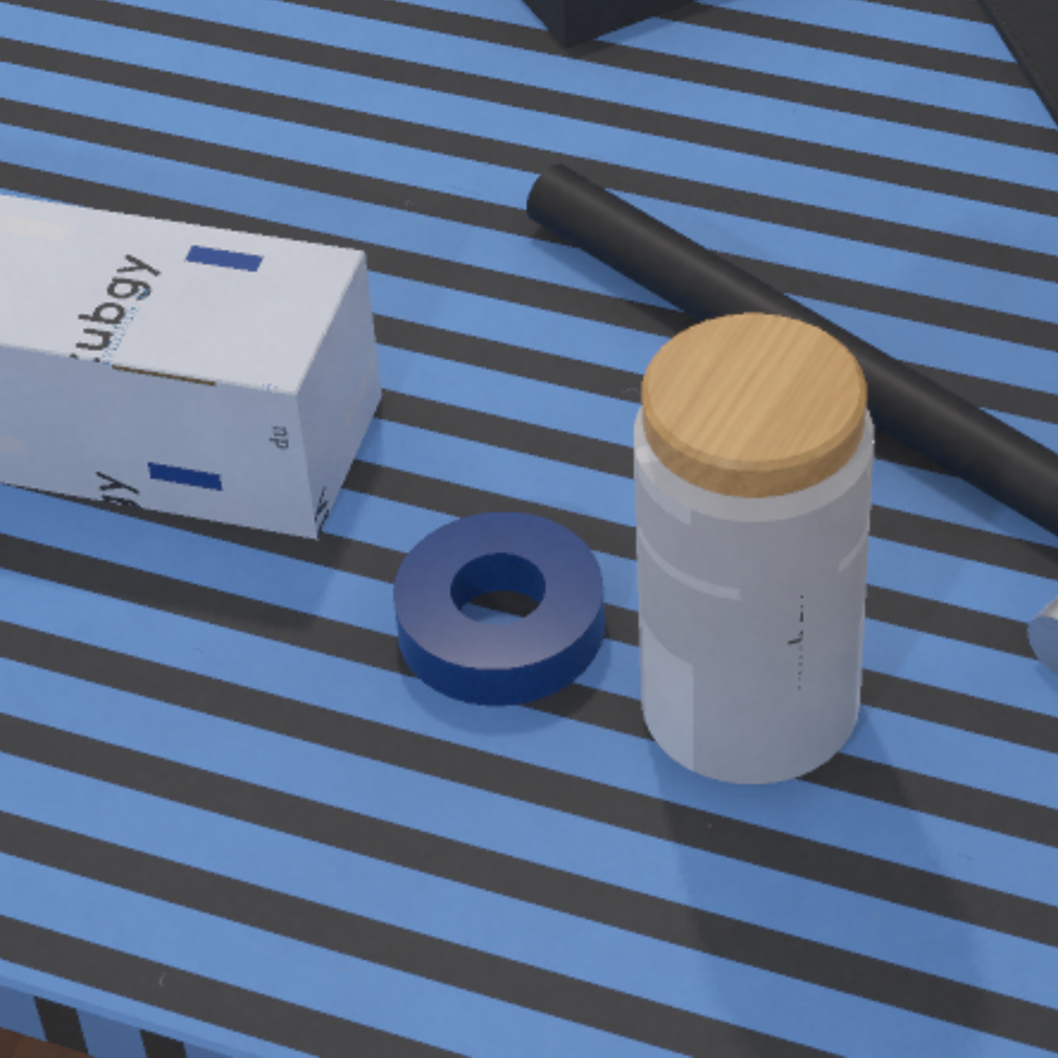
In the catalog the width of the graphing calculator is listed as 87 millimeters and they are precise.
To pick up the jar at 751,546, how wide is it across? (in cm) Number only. 6.8
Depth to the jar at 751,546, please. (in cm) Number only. 83.7
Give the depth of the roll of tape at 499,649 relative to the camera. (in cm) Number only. 94.4
